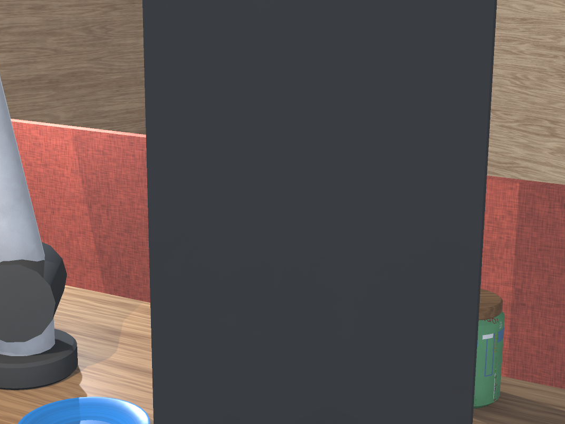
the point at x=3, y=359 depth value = 134 centimeters
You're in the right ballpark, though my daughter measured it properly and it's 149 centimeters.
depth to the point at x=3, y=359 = 149 centimeters
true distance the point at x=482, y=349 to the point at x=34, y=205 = 112 centimeters
